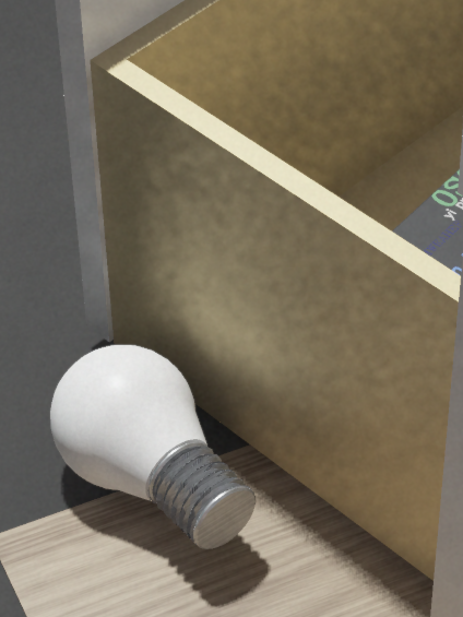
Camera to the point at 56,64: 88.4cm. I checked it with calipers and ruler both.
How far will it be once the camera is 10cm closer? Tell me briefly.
That comes to 78.4cm.
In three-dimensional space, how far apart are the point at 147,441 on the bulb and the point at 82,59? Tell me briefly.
Straight line: 12.4cm.
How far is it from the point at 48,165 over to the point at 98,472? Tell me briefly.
18cm
